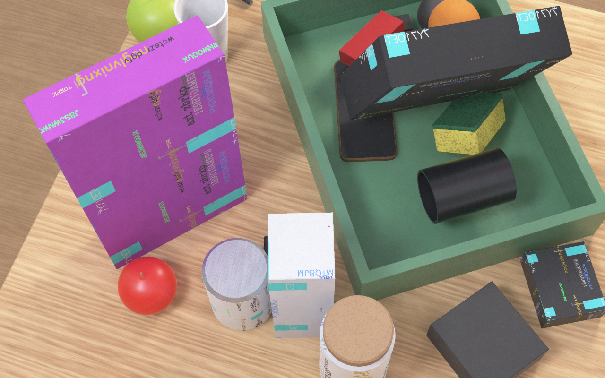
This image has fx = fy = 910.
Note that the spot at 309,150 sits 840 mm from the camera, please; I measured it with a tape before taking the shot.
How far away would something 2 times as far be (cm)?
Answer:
168
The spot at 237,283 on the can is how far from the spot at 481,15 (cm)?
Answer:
39.8
